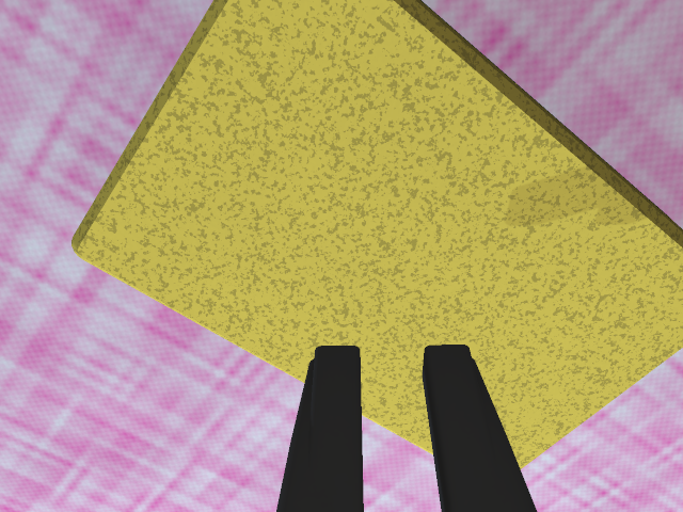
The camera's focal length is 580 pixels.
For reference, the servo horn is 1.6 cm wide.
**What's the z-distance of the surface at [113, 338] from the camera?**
approx. 16.6 cm

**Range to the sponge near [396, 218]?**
approx. 10.6 cm

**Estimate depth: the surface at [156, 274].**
approx. 11.3 cm

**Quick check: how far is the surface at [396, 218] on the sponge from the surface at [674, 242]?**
approx. 5.3 cm

